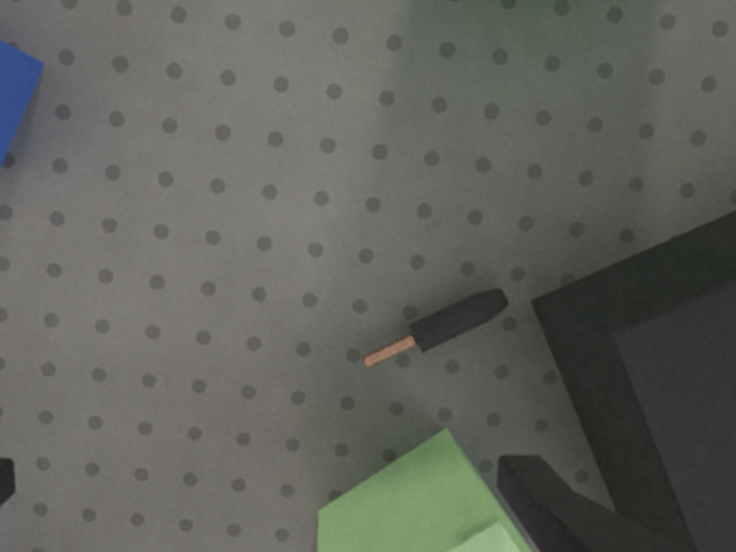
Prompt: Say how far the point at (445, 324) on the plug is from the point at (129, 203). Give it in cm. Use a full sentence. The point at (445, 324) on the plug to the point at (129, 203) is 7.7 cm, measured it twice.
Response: A string stretched from the point at (445, 324) on the plug to the point at (129, 203) would measure 7.7 centimetres.

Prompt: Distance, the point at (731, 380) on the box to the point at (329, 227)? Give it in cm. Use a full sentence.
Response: A straight line from the point at (731, 380) on the box to the point at (329, 227) would be 8.1 centimetres long.

